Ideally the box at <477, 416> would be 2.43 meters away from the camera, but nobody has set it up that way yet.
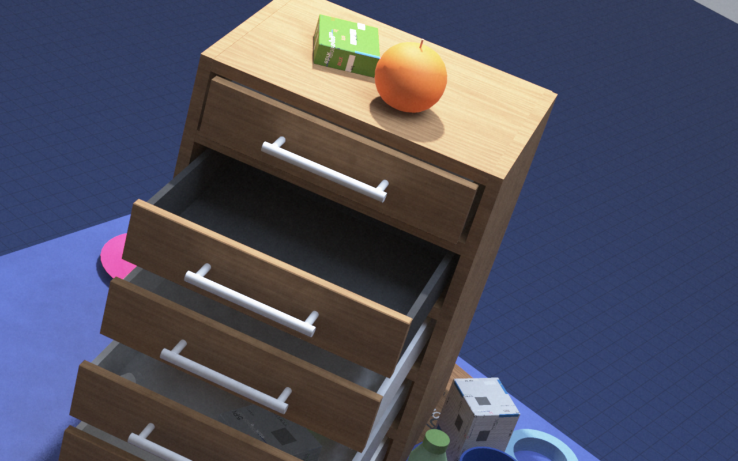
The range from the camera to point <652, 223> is 4.44 meters.
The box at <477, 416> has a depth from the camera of 1.72 meters.
